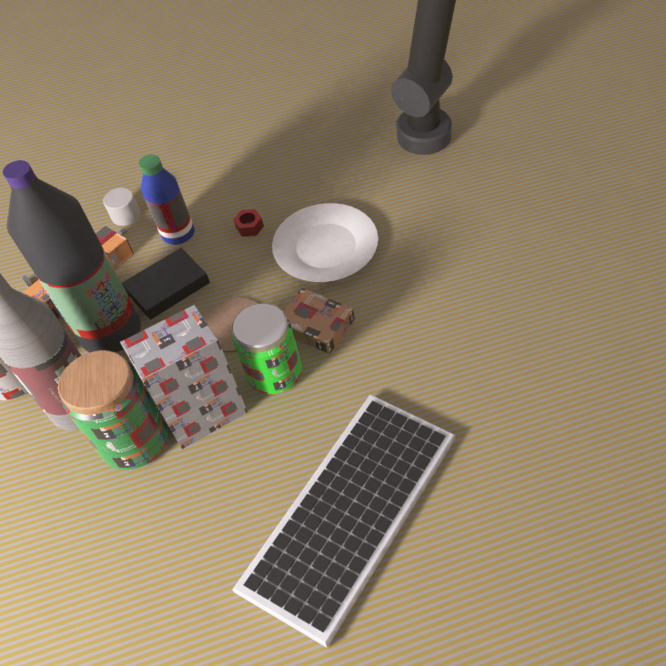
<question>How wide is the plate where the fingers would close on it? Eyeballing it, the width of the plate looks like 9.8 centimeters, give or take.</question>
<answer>16.1 centimeters or so.</answer>
